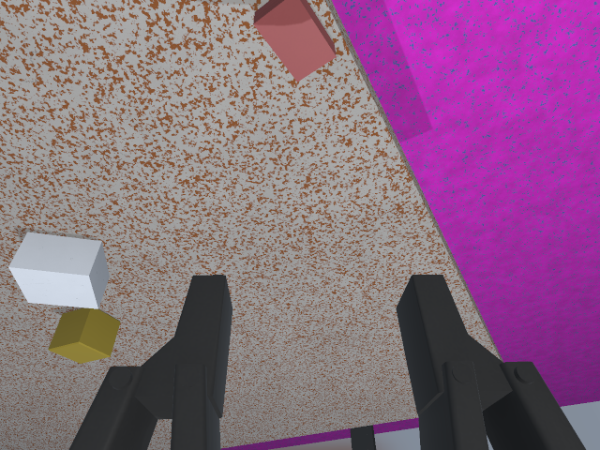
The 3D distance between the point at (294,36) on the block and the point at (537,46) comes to 1.12 m.
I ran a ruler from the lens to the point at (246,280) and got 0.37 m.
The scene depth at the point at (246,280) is 0.37 m.
